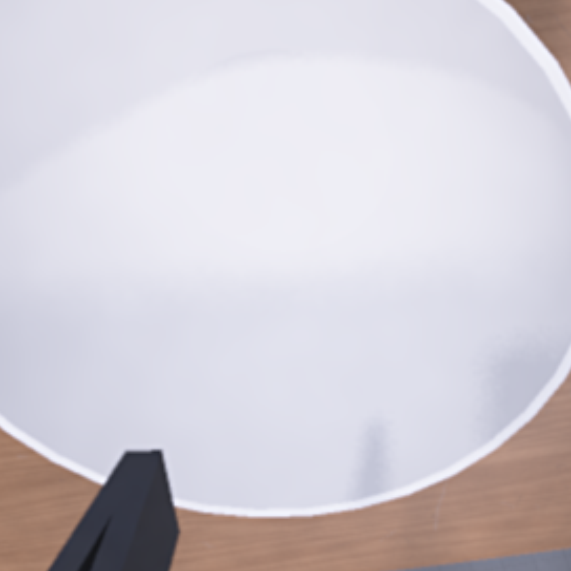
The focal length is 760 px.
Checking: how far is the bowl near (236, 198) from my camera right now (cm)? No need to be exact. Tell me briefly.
Close to 25 centimeters.
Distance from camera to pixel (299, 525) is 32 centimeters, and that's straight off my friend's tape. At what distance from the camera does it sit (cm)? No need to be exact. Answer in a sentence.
It's 32 centimeters.
